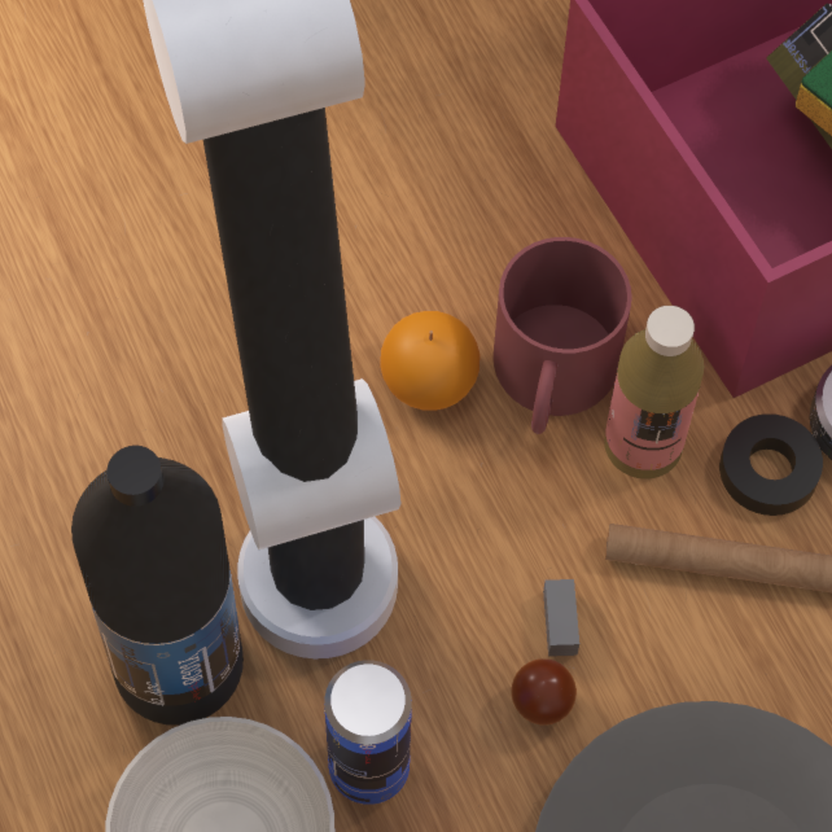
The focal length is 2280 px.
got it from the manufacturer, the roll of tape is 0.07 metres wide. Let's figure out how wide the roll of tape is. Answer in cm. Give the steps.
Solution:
Real size = 7.0 cm, as given
No estimate is needed, so the answer is 7.0 cm.
